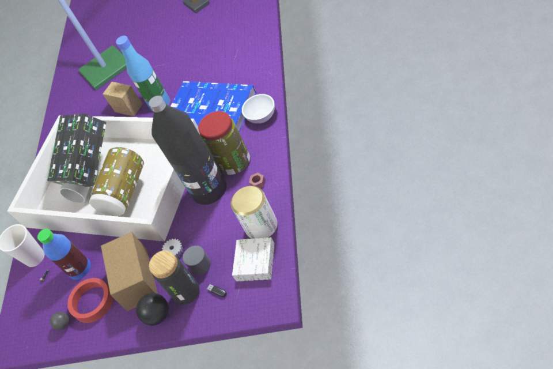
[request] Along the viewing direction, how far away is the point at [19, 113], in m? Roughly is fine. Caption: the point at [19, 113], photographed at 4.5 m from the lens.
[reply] 4.5 m
